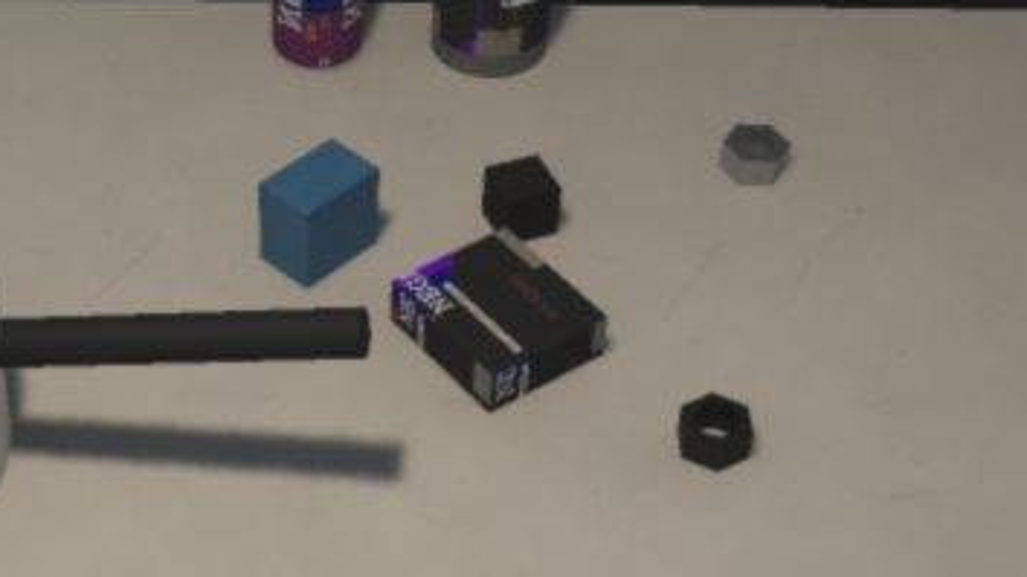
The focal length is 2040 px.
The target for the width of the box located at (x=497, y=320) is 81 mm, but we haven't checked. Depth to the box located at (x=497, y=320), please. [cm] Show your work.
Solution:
Physical size ≈ 8.5 cm
Edges: (438, 260), (560, 376)
Size in the image = √((560 − 438)² + (376 − 260)²) = 168 px
Depth = focal length × physical size / size in the image = 2040 × 8.5 / 168 = 103.2 cm
